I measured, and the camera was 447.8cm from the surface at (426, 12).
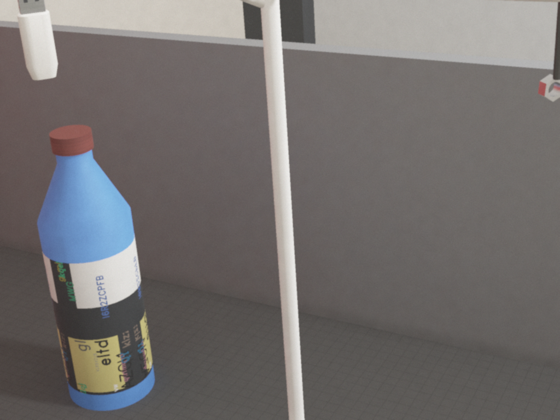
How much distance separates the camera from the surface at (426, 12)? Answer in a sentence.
It's 447.8cm away.

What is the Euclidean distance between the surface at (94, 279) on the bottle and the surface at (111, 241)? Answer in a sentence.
It comes to 3.7cm.

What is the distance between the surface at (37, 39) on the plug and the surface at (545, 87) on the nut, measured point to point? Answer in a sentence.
It comes to 28cm.

